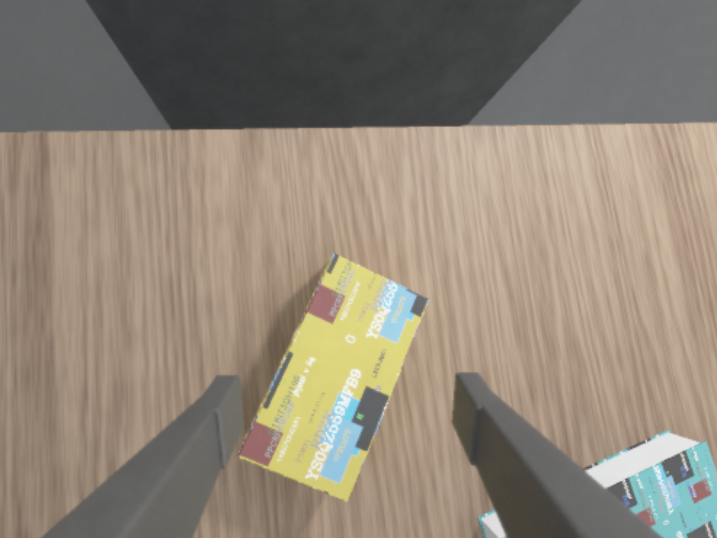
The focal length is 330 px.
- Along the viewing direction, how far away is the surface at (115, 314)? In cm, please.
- In camera coordinates, the surface at (115, 314) has a depth of 21 cm.
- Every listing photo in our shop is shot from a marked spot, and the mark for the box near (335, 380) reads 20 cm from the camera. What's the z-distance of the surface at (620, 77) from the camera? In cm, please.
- The surface at (620, 77) has a depth from the camera of 119 cm.
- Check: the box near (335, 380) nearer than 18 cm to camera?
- No
